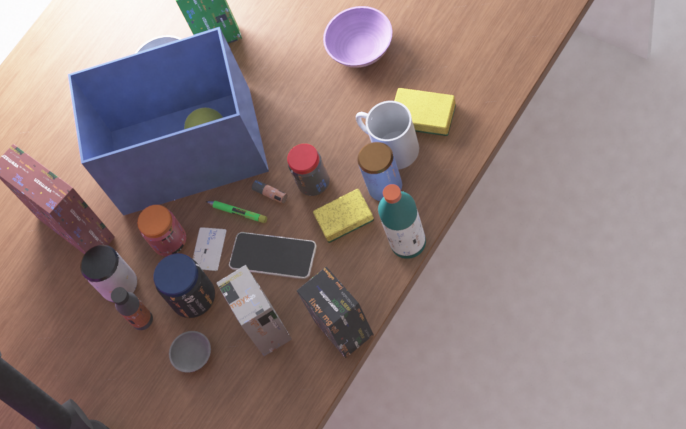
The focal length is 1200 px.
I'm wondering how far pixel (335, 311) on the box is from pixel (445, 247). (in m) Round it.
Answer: 0.9 metres
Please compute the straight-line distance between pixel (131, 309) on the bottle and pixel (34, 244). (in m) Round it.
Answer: 0.3 metres
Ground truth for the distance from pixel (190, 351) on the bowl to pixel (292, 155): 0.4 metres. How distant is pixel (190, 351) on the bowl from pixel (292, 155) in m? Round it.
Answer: 0.4 metres
